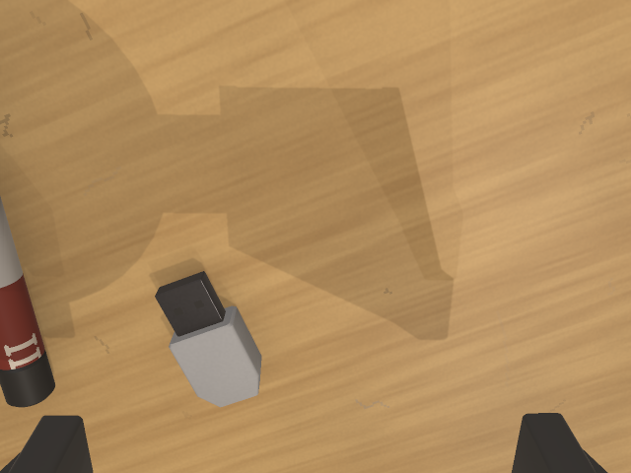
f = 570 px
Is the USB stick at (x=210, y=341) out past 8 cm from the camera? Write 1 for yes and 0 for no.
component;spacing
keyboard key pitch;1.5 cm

1

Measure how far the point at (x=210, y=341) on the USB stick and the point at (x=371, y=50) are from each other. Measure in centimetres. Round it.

7

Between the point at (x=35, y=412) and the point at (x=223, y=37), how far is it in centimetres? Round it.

11

